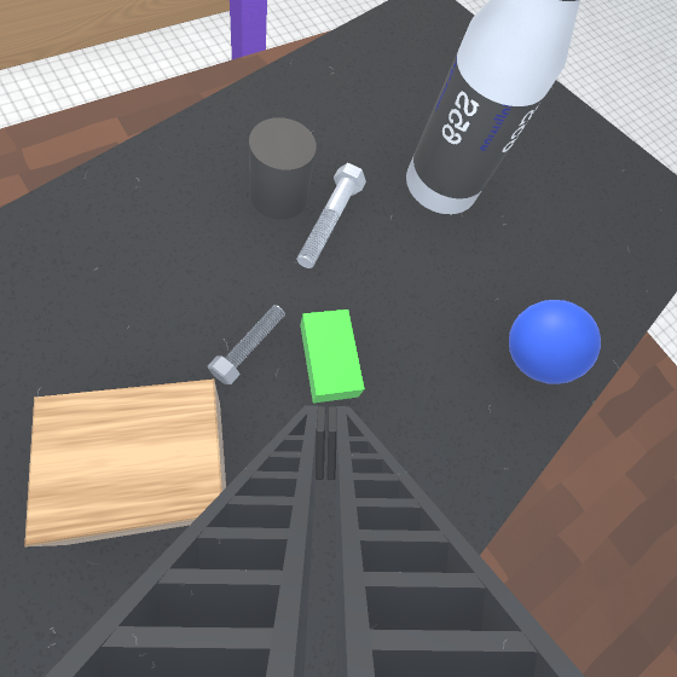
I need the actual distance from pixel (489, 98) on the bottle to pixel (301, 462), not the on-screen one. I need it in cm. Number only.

19.4

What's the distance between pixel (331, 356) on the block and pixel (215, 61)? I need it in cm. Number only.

165.2

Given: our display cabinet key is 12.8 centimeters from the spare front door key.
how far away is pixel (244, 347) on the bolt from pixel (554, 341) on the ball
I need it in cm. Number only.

14.6

